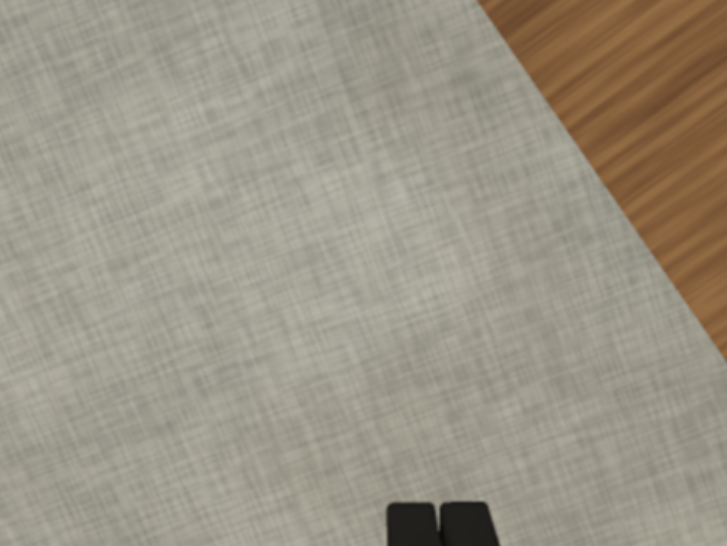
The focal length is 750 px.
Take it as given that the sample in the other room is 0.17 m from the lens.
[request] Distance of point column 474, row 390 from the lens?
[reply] 0.274 m
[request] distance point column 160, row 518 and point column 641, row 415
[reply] 0.182 m
